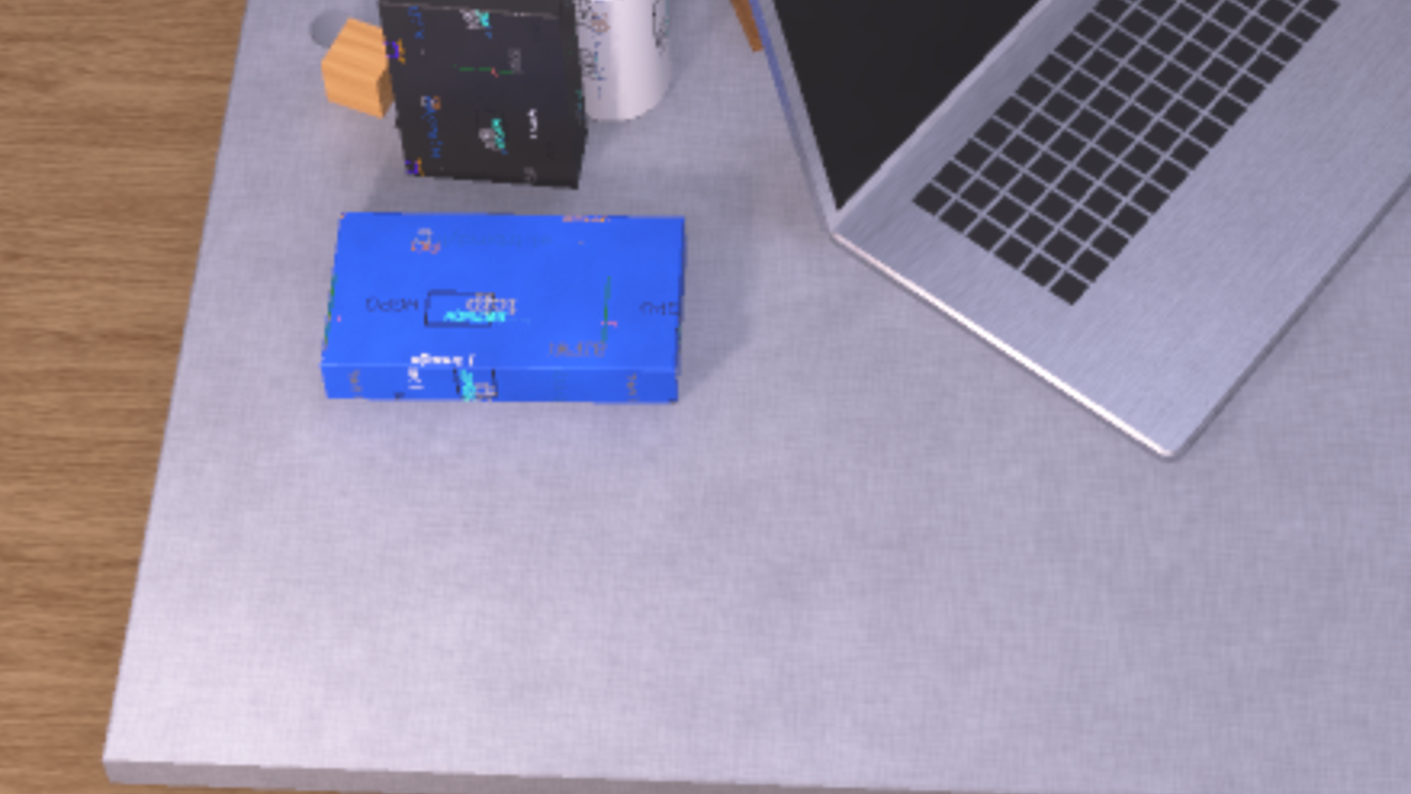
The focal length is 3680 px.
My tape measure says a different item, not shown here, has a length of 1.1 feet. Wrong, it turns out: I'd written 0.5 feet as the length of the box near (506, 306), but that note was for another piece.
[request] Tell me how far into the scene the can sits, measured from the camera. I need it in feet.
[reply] 6.6
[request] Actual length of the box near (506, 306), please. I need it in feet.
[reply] 0.6
